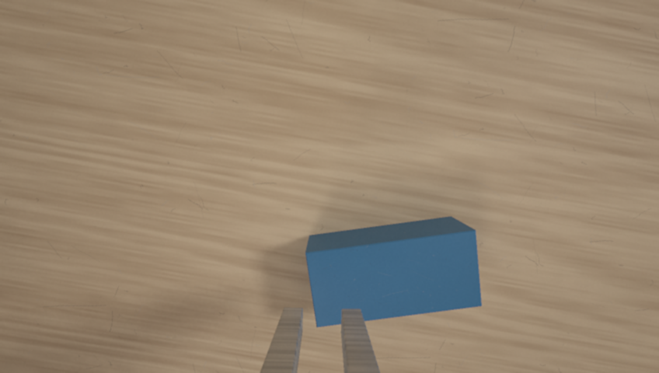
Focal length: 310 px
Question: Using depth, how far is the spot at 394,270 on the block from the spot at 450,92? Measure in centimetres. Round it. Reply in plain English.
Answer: Measured in 3D, the distance from the spot at 394,270 on the block to the spot at 450,92 is 9 cm.

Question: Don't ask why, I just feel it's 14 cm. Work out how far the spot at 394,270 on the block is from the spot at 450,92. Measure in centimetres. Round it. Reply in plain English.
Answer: Going straight from the spot at 394,270 on the block to the spot at 450,92 covers 9 cm.

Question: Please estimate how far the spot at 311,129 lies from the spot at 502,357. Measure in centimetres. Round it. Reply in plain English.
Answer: In the real scene, the spot at 311,129 and the spot at 502,357 are separated by 16 cm, point to point.

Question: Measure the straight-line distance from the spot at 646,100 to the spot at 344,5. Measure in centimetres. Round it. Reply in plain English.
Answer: Between the spot at 646,100 and the spot at 344,5, the distance is 15 cm.

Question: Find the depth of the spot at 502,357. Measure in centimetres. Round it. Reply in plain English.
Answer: In camera coordinates, the spot at 502,357 has a depth of 17 cm.

